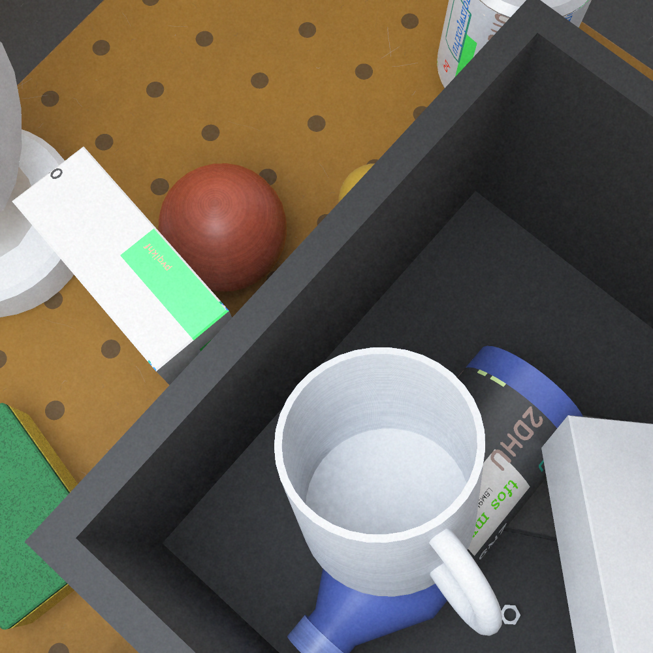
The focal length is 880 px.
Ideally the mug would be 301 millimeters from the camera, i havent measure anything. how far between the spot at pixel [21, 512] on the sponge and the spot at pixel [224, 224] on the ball ~181 millimeters.
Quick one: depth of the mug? ~414 millimeters.
